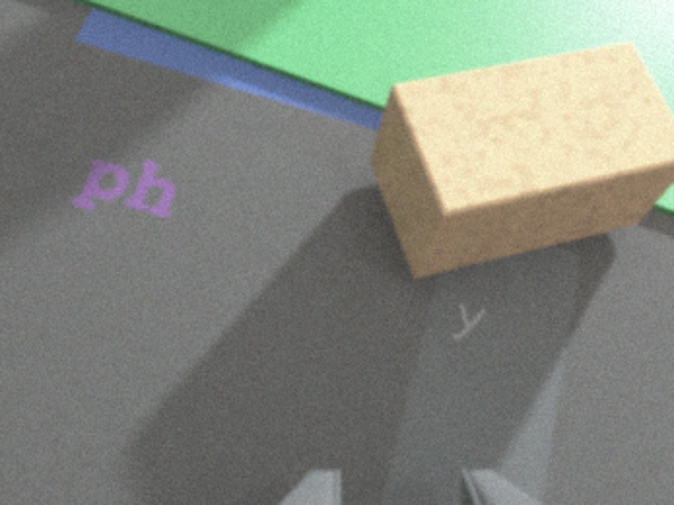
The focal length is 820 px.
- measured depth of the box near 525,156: 18 cm
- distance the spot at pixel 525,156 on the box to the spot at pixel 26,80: 13 cm
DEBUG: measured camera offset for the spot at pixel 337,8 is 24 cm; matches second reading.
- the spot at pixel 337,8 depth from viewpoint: 24 cm
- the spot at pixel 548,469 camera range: 19 cm
